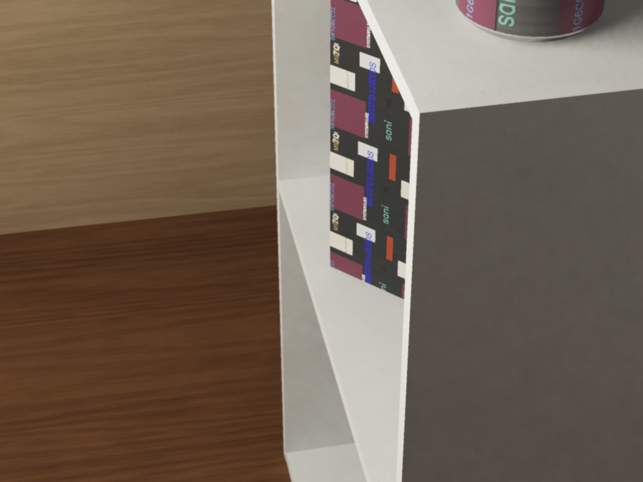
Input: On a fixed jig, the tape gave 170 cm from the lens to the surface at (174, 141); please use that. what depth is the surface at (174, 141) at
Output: 170 cm
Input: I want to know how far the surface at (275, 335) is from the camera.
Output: 158.7 cm
